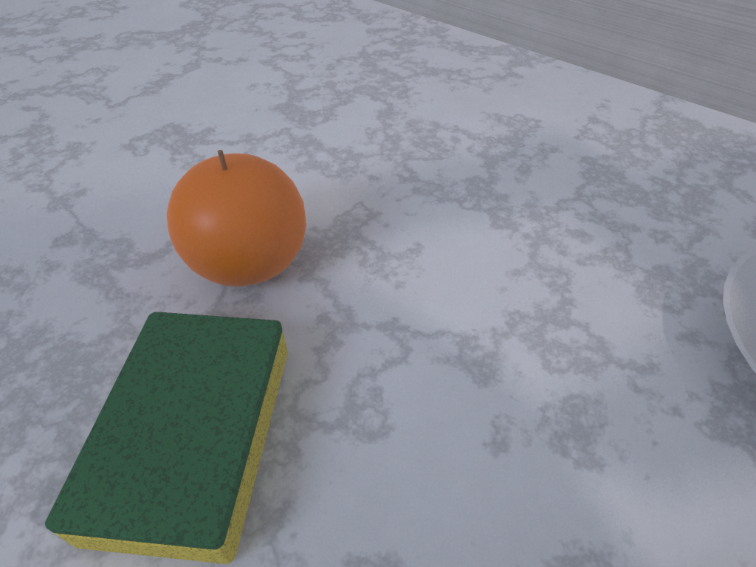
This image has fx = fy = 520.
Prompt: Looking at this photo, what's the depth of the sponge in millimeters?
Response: Around 205 mm

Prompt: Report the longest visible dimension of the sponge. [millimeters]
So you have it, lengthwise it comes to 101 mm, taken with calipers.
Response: 101 mm

